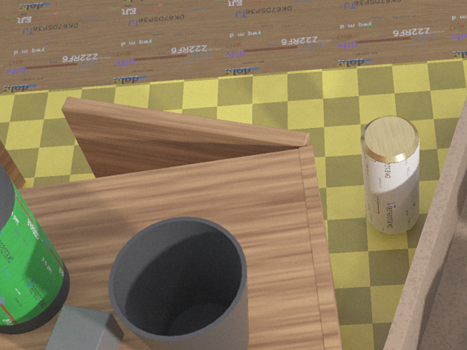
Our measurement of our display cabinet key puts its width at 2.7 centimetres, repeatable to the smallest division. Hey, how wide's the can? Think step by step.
Depth ≈ 88.9 cm
Opposite edges: (363, 175), (419, 175)
Size in pixels = 419 - 363 = 56 px
Focal length ≈ 960 px
Actual size = depth · size in pixels / focal length = 88.9 · 56 / 960 = 5.2 cm
